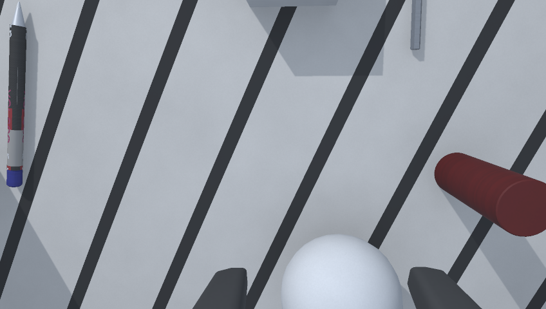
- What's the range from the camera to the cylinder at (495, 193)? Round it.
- roughly 15 cm
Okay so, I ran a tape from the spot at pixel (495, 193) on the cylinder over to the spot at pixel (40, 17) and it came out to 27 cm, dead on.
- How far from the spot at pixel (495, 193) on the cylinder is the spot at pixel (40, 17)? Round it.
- 27 cm
